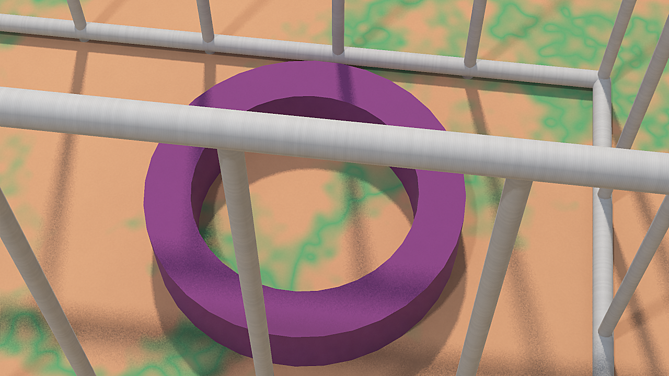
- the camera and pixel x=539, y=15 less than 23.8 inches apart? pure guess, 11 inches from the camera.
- Yep.
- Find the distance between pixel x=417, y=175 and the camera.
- 14.4 inches.
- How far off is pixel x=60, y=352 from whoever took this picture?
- 14.1 inches.
